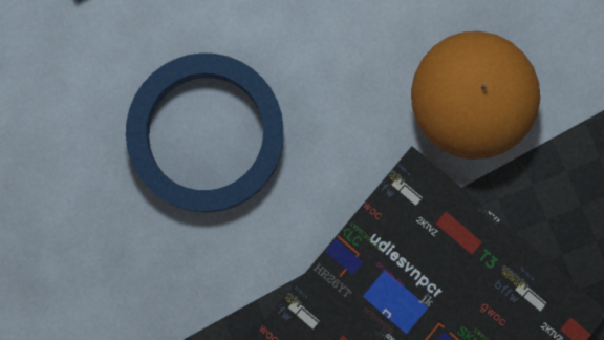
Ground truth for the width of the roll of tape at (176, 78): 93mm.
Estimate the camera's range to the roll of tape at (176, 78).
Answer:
It's 856mm away.
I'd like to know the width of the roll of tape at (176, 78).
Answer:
Based on your figure, 93mm.
